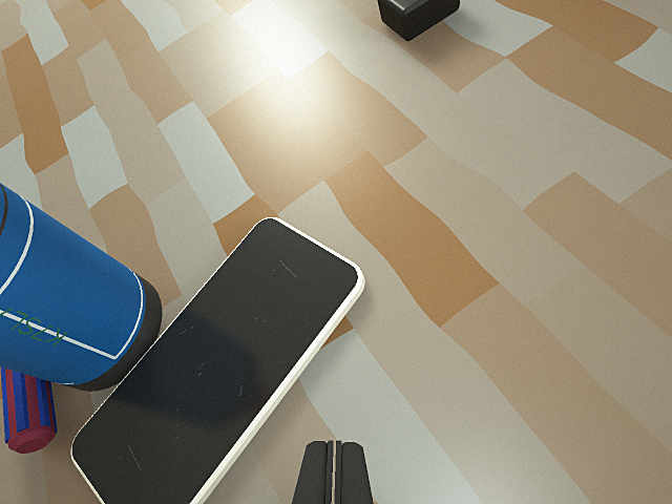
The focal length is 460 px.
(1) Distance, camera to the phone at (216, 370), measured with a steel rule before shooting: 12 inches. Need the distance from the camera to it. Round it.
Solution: 12 inches
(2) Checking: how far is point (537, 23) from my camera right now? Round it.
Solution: ~15 inches
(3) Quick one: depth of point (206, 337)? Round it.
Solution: ~13 inches
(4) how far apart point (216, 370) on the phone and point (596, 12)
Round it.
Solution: ~16 inches
